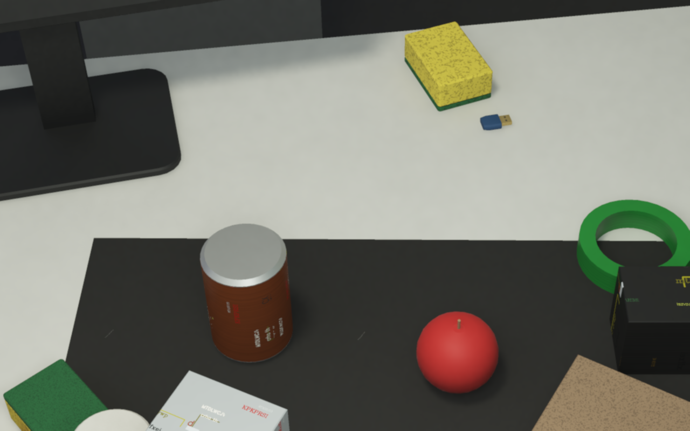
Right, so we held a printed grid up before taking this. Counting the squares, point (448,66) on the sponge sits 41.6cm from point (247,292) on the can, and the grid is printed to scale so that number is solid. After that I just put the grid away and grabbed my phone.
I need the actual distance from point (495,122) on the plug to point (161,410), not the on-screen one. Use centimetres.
It comes to 59.2cm.

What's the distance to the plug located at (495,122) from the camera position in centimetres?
Depth: 136.8cm.

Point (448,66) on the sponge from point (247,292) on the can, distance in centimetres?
I get 41.6cm.

